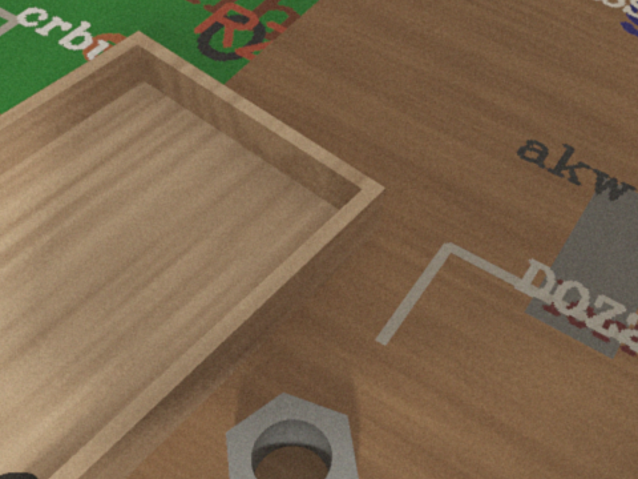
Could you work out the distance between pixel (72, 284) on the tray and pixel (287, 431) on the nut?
Approx. 2.7 in

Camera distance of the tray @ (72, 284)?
Approx. 8.4 in

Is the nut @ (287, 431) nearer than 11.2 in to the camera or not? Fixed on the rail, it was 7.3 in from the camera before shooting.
Yes

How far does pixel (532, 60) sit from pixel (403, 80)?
Approx. 1.8 in

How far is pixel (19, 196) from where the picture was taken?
Approx. 9 in

